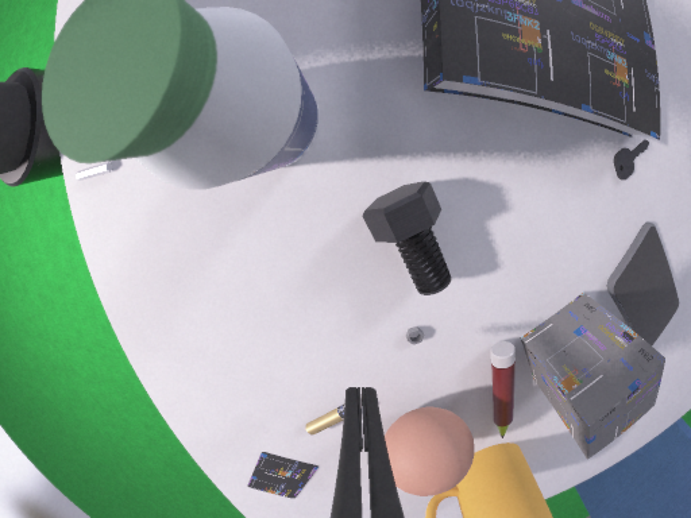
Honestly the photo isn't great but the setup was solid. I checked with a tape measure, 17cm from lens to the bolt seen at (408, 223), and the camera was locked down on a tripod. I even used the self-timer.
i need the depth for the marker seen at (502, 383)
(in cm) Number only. 24.2
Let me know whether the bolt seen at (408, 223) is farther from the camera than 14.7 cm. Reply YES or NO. YES
